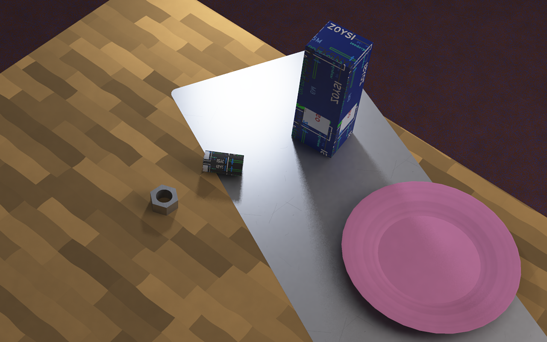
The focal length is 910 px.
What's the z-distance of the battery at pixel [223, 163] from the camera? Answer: About 5 feet.
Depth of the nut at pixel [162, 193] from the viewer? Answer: About 5 feet.
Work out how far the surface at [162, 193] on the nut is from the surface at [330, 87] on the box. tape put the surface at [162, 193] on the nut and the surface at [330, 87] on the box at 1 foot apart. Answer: 1 foot.
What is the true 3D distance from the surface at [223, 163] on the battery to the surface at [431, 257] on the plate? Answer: About 1 foot.
